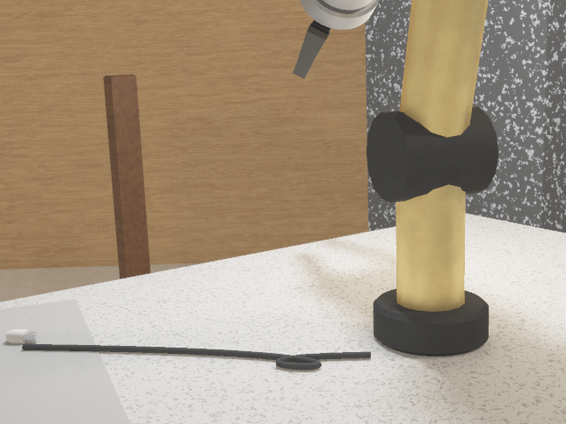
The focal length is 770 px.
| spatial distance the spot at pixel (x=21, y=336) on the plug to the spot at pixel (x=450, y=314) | 0.402 metres |
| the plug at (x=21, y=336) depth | 0.734 metres |
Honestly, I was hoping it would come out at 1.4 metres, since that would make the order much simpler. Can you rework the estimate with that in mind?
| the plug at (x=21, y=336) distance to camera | 0.734 metres |
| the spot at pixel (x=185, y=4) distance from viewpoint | 3.947 metres |
